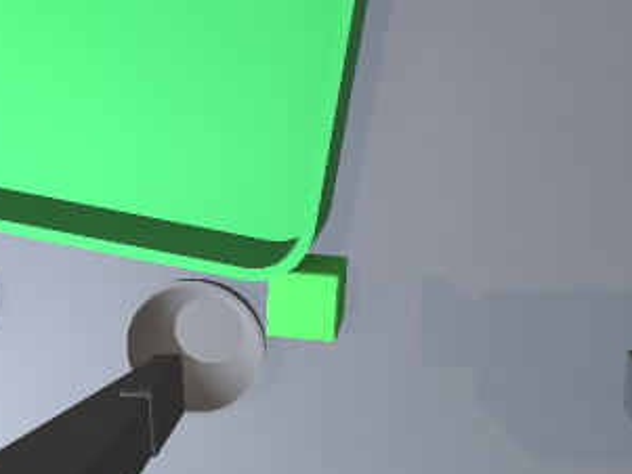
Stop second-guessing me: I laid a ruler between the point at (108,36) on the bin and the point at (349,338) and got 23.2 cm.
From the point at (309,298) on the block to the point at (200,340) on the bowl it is 9.4 cm.
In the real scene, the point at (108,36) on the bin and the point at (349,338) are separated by 23.2 cm, point to point.
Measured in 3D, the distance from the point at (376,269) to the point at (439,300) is 4.4 cm.
